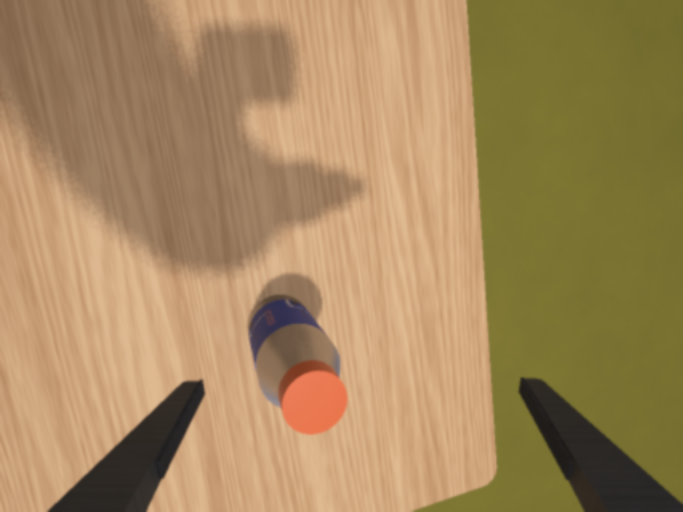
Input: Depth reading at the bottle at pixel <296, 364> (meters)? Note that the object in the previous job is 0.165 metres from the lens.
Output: 0.2 metres
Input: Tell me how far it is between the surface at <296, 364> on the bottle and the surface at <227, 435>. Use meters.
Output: 0.144 metres
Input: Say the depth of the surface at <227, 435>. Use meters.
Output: 0.306 metres
